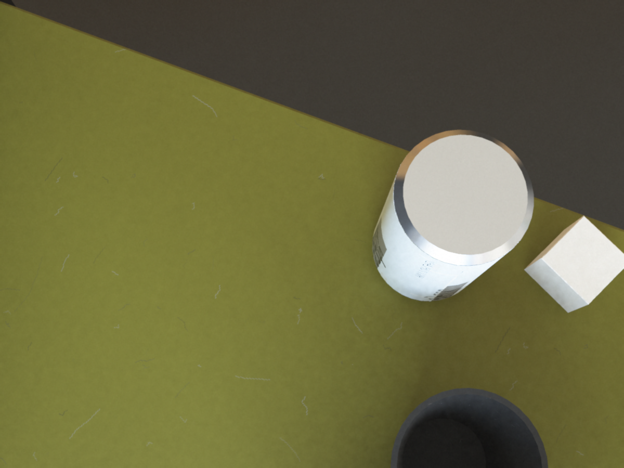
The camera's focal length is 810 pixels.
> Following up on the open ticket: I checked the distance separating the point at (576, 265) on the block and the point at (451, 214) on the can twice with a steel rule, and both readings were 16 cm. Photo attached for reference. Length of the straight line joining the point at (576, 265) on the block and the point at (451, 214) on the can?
I get 16 cm.
